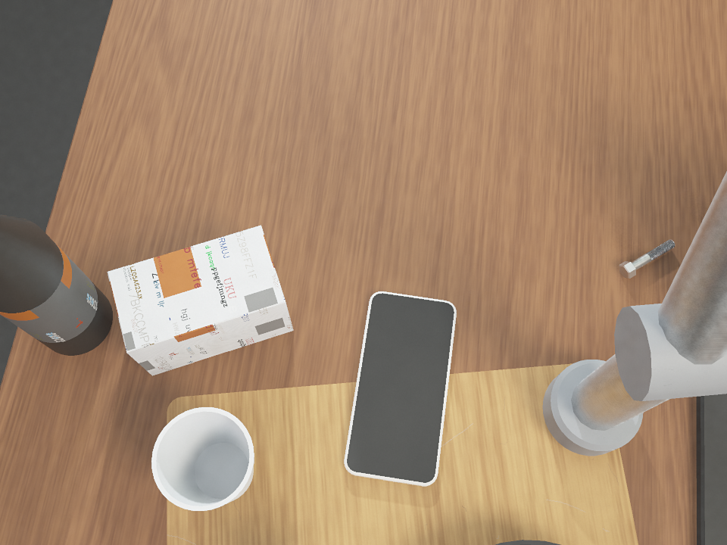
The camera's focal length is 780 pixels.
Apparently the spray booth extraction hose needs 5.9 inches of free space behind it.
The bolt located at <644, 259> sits 25.6 inches from the camera.
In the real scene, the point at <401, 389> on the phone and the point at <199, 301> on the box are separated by 6.7 inches, point to point.
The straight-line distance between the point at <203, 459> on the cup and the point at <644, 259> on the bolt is 15.4 inches.
